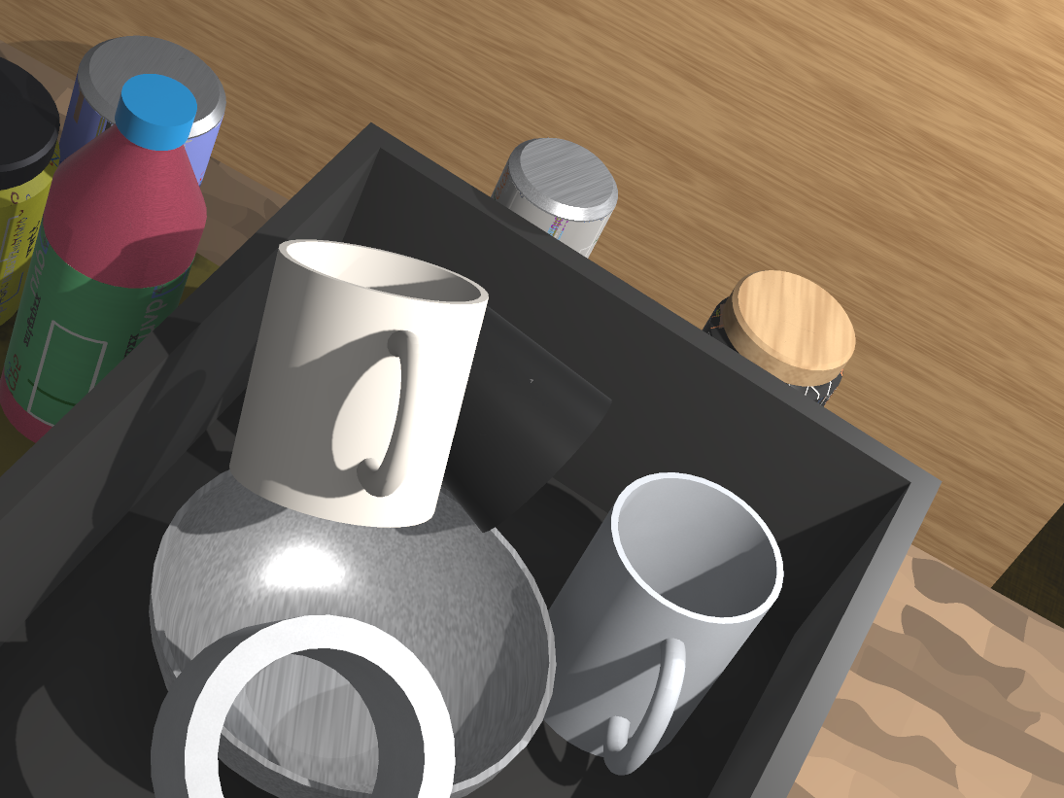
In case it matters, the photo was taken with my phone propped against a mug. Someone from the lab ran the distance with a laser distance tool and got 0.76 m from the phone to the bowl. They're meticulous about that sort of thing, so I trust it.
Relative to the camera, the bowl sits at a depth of 0.76 m.
